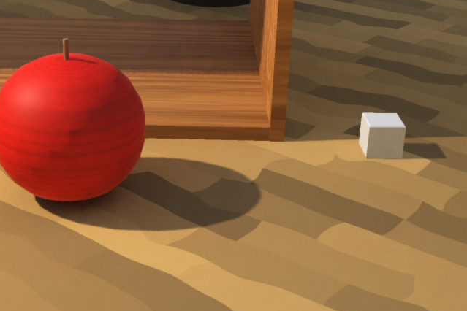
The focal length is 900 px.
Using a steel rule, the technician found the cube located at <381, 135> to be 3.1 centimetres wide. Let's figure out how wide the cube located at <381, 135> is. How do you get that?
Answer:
Real span ≈ 3.1 cm (from the question)
No estimate is needed, so the answer is 3.1 cm.
